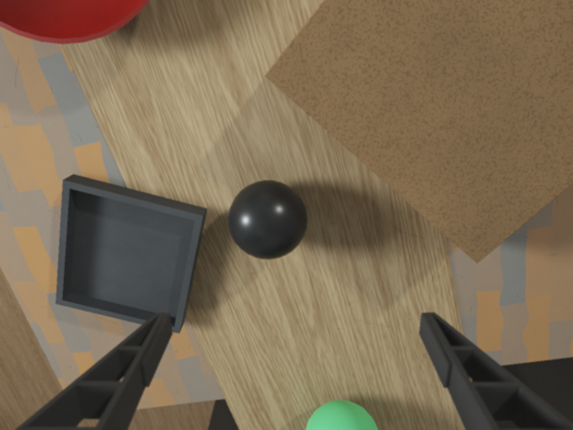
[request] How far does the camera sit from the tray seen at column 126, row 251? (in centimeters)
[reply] 34.4 cm
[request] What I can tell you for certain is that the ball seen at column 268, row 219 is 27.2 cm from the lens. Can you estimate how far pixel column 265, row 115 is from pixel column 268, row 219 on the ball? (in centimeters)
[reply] 8 cm
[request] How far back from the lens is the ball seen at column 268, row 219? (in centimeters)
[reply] 27.2 cm
